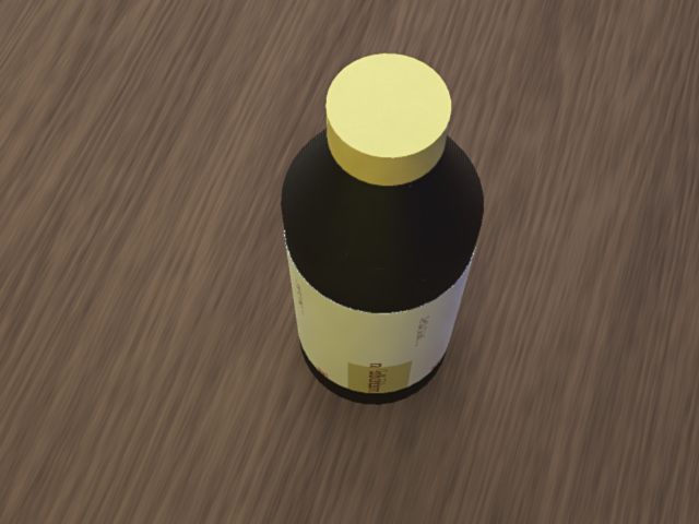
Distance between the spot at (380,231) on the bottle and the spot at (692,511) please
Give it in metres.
0.176
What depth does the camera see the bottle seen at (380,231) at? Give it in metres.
0.239
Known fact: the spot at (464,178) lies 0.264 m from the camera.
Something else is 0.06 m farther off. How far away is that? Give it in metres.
0.324
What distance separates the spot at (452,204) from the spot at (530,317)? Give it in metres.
0.138
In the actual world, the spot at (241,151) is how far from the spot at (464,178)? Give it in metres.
0.174
